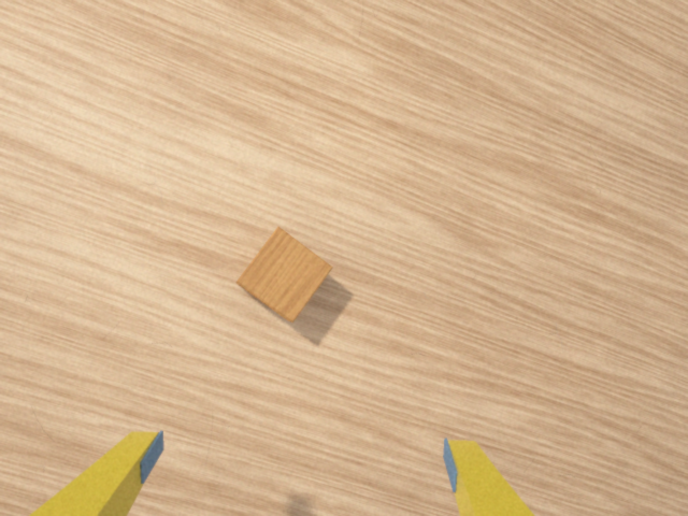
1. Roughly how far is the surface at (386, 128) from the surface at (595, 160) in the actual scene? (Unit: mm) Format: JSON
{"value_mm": 106}
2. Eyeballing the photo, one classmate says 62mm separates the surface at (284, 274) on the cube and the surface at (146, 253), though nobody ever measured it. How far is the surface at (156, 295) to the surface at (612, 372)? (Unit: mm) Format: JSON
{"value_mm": 213}
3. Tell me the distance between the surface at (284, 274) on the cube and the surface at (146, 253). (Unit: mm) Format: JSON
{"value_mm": 61}
